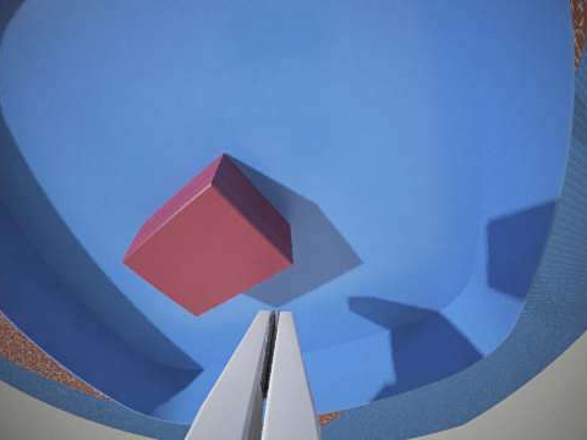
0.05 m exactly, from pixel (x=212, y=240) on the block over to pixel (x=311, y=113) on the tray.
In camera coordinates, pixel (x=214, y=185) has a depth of 0.08 m.
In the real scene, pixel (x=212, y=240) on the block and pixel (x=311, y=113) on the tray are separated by 0.05 m, point to point.
